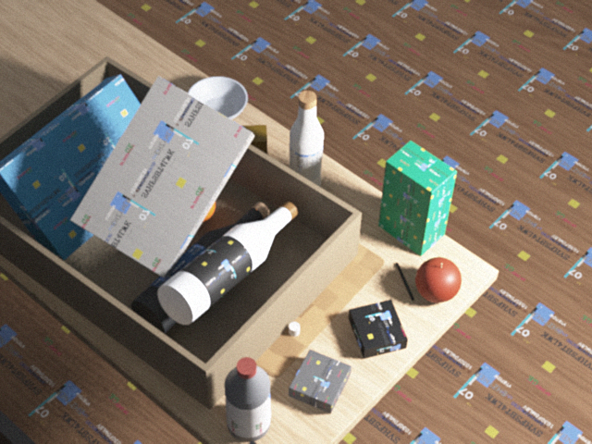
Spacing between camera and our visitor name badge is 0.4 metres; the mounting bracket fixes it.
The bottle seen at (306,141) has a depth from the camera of 2 metres.
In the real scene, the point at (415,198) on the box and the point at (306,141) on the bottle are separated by 0.2 metres, point to point.
